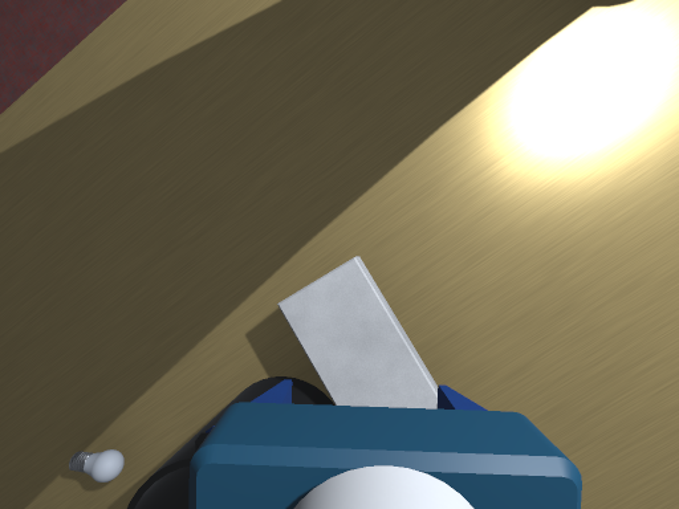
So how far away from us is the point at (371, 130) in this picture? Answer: 22.7 cm
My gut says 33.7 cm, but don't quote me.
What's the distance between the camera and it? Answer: 22.7 cm
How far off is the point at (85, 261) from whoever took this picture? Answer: 25.6 cm
